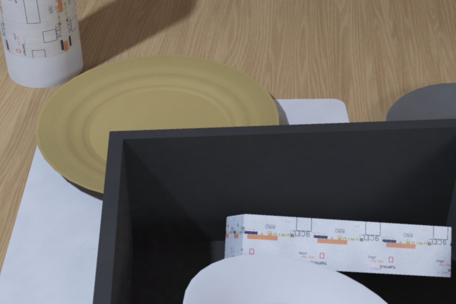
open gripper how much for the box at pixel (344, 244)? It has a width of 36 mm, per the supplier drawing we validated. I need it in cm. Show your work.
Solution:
True size = 3.6 cm (given)
So the width is 3.6 cm.
